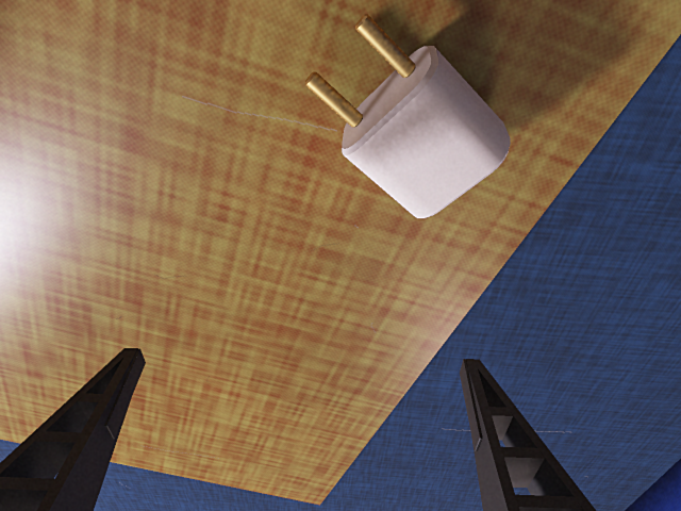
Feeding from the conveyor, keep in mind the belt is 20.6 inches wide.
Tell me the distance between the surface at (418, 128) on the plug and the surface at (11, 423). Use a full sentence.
From the surface at (418, 128) on the plug to the surface at (11, 423) it is 11.7 inches.
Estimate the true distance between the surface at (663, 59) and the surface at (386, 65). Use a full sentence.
The 3D distance between the surface at (663, 59) and the surface at (386, 65) comes to 2.9 inches.
